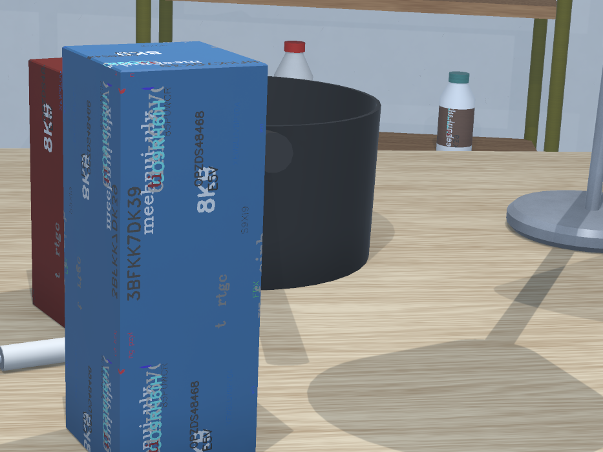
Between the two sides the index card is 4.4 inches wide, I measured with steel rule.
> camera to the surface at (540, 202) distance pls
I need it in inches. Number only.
44.2
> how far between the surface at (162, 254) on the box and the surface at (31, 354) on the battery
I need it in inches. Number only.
7.3
